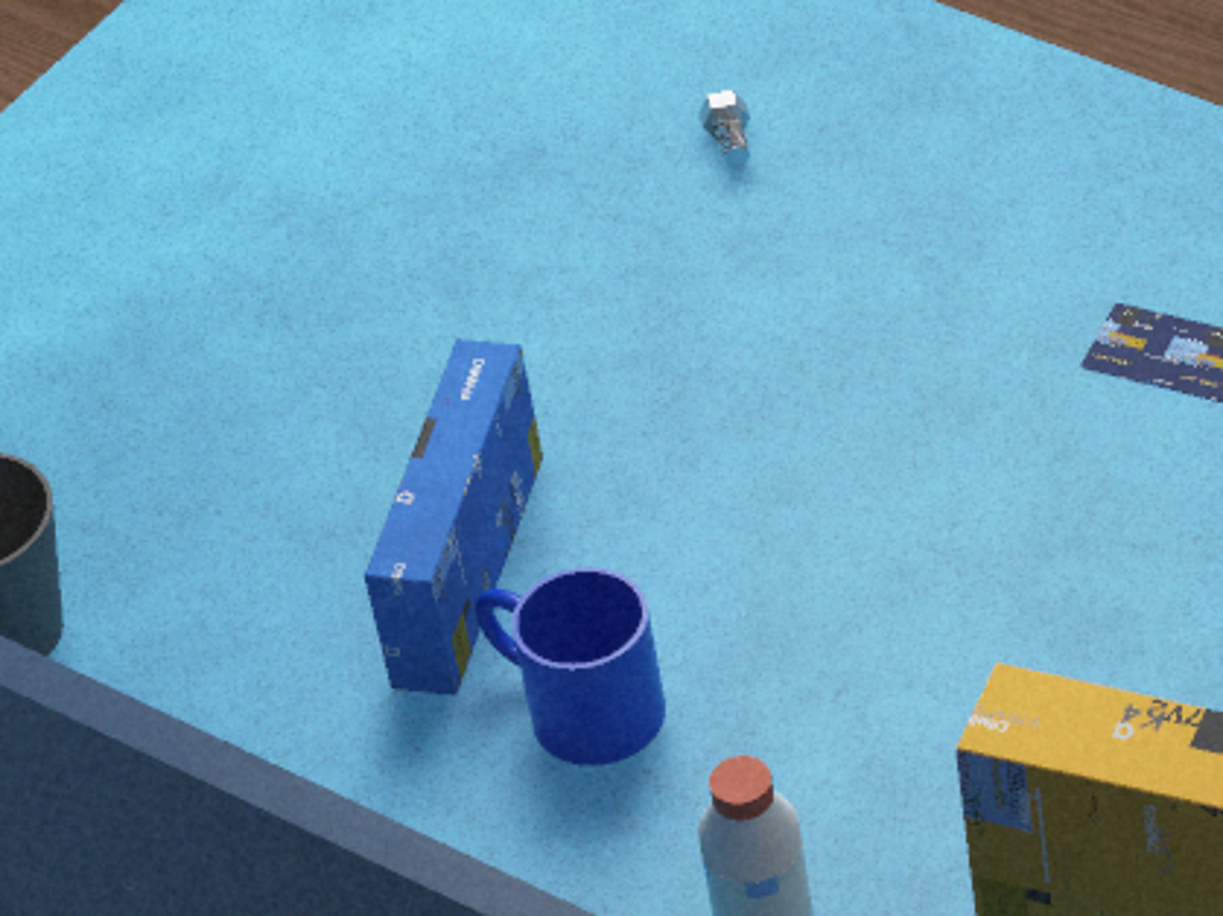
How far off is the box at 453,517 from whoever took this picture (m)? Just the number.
2.58
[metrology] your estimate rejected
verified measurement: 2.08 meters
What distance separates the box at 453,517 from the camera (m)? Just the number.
2.08
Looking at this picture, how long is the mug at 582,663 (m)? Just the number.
0.08
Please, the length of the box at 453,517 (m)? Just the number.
0.16
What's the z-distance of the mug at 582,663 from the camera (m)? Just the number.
2.11
